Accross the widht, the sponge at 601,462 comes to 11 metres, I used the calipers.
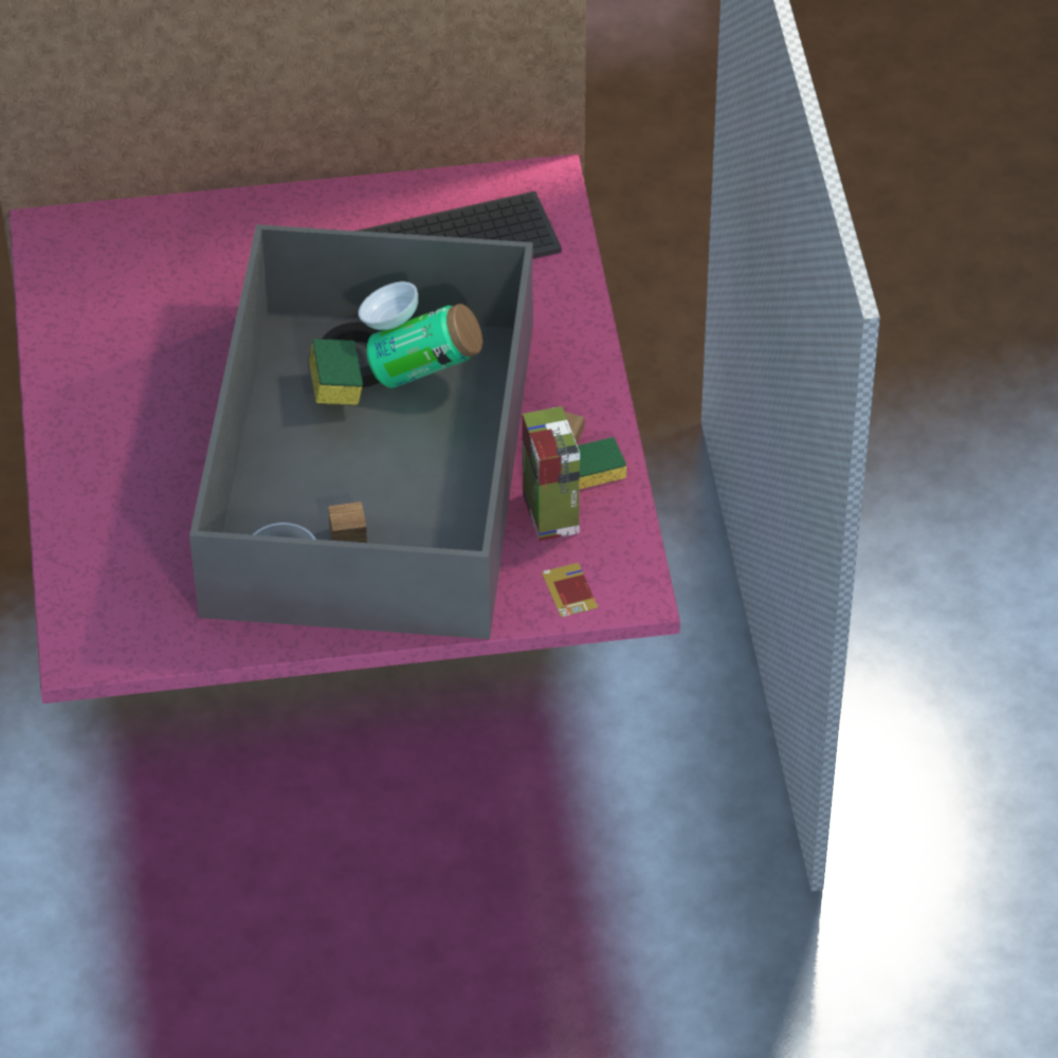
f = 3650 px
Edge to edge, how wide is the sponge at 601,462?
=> That 11 metres doesn't fit this picture. I'd estimate 0.06 metres.
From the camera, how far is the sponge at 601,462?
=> Roughly 5.13 metres
